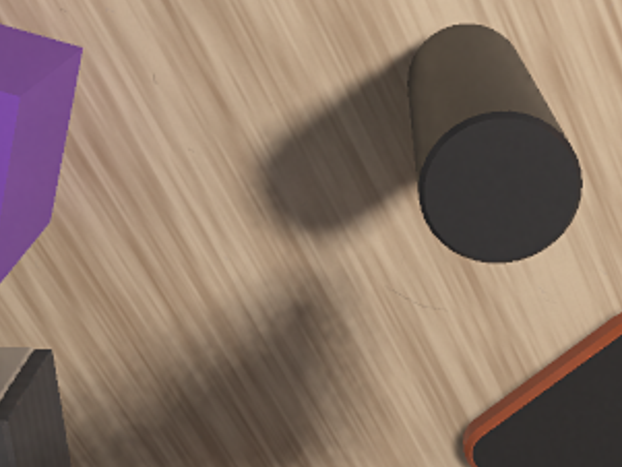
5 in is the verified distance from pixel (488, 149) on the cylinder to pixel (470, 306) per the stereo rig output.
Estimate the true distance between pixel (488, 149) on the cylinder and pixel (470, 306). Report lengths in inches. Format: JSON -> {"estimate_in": 5}
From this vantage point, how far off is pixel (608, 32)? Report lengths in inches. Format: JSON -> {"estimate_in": 10.7}
